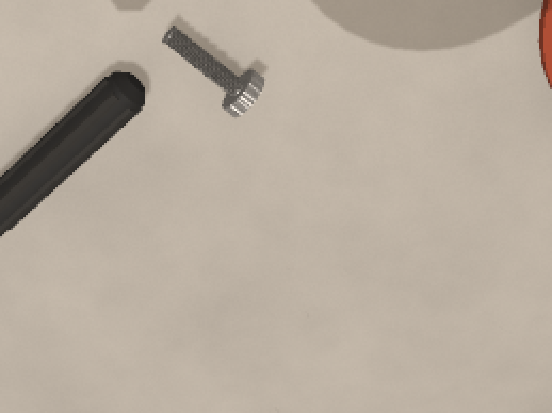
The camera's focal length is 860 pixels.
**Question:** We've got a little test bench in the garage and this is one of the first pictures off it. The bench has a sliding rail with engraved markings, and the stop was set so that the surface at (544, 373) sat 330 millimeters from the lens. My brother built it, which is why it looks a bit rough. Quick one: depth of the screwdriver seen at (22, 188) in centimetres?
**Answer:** 25.6

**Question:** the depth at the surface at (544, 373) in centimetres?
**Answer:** 33

